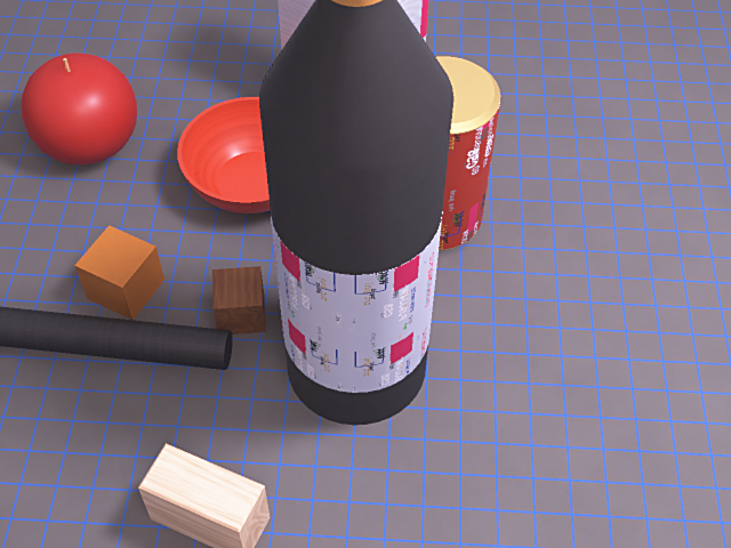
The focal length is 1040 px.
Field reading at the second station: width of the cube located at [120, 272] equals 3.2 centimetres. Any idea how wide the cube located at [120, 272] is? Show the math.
Real size = 3.2 cm, as given
No estimate is needed, so the answer is 3.2 cm.
